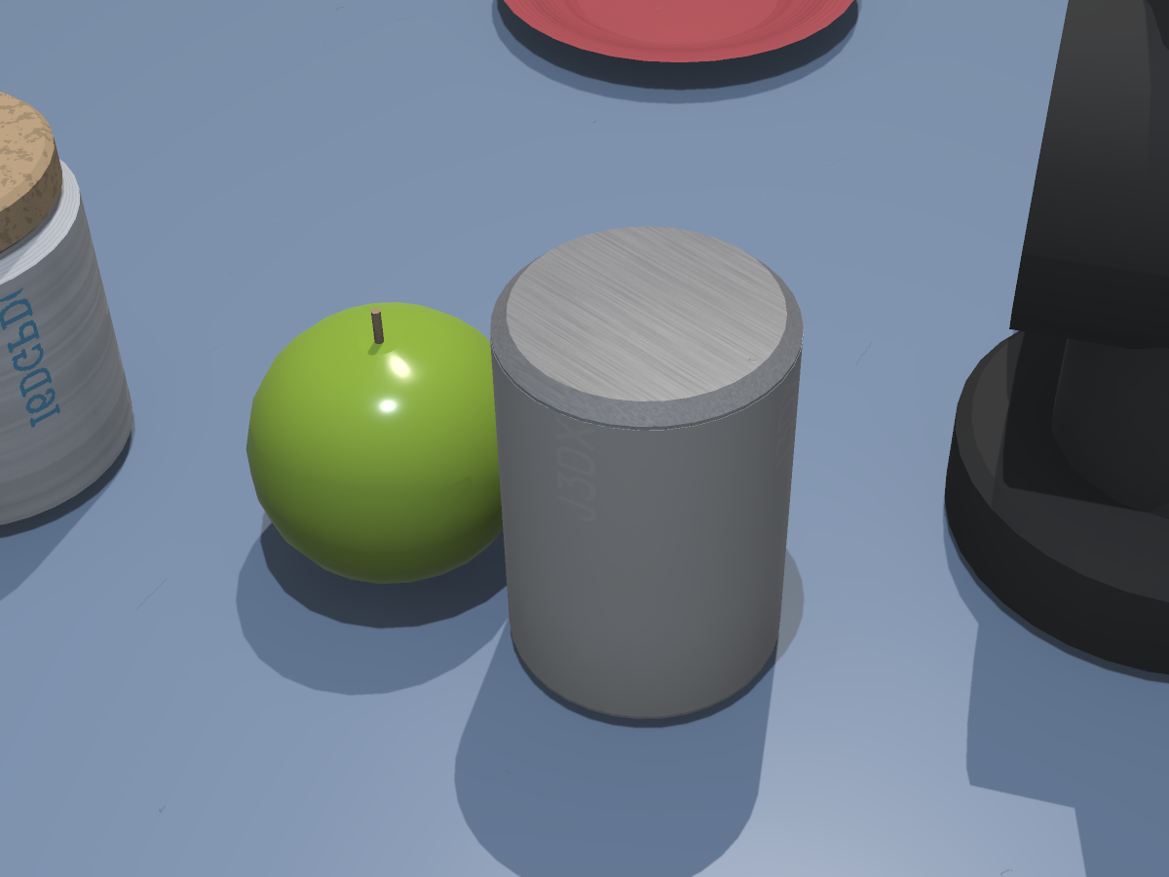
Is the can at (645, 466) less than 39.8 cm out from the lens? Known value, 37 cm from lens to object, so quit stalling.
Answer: yep
